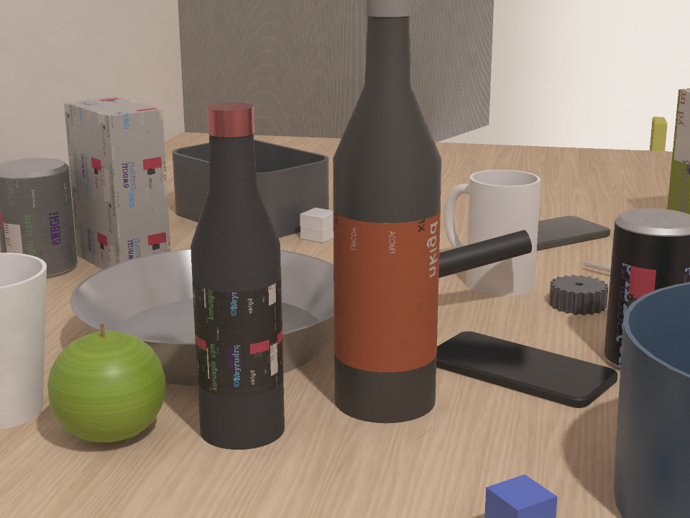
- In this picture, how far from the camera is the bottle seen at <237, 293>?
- 0.682 m
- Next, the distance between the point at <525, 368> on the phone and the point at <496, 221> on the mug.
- 0.199 m
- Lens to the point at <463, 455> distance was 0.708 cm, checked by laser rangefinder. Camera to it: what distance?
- It looks closer to 0.708 m, so I'd double-check that 0.708 cm.
